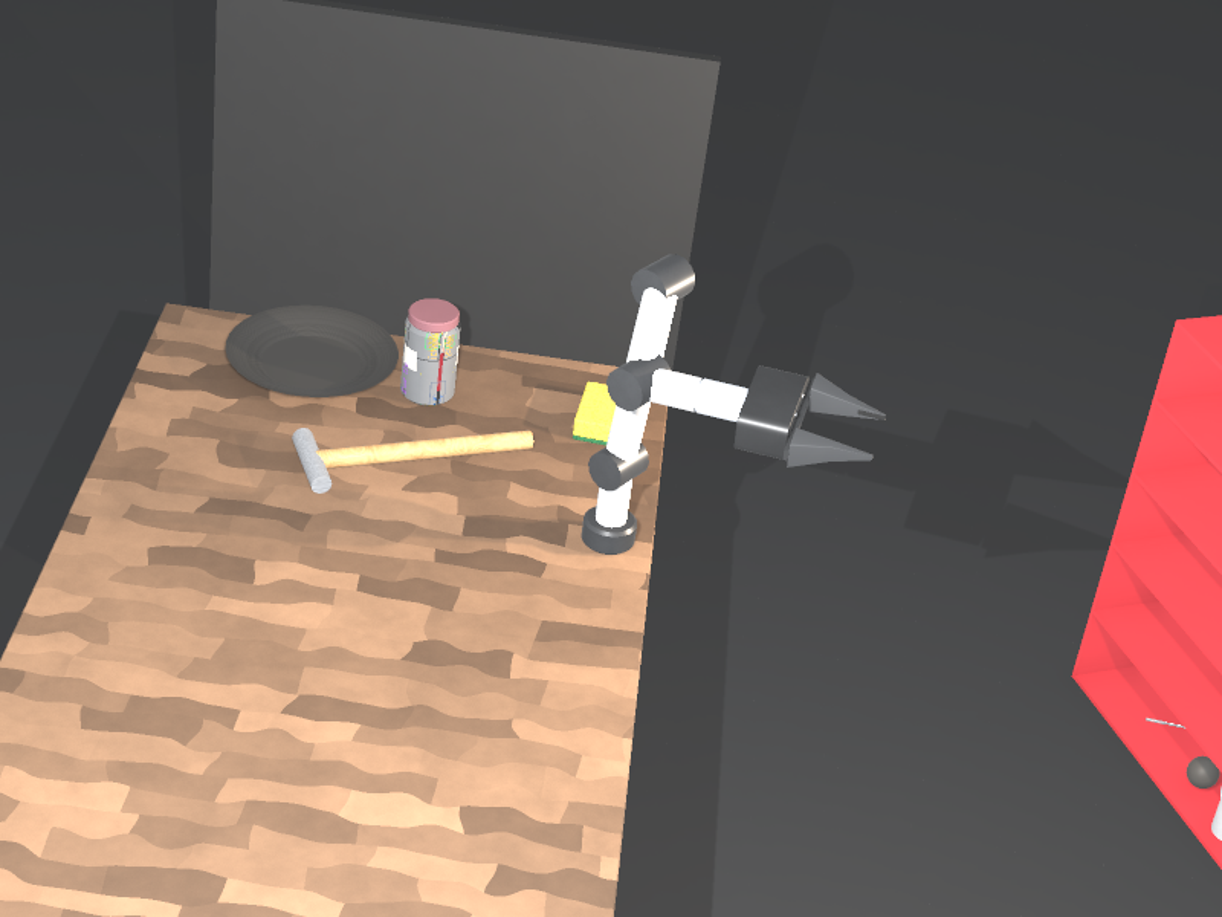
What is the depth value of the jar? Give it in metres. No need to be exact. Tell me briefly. The camera is separated from the jar by 3.1 metres.
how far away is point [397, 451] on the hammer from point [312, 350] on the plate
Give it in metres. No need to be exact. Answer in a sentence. Measured in 3D, the distance from point [312, 350] on the plate to point [397, 451] on the hammer is 0.3 metres.
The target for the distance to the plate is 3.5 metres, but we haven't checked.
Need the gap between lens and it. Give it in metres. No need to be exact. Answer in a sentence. The range from the camera to the plate is 3.3 metres.
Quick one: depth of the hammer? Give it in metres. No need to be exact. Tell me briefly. The hammer is at a depth of 3.1 metres.
